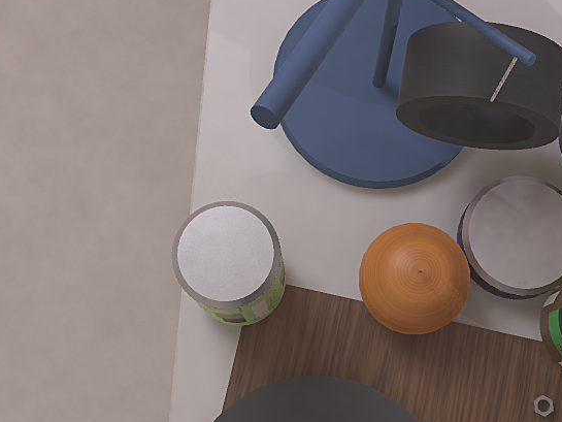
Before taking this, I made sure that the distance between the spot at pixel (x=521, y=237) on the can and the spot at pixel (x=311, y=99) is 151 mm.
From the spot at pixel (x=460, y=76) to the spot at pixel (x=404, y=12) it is 143 mm.
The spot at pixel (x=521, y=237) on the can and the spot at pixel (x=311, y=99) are 151 mm apart.
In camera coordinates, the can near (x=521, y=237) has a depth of 568 mm.
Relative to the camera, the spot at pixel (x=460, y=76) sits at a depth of 486 mm.
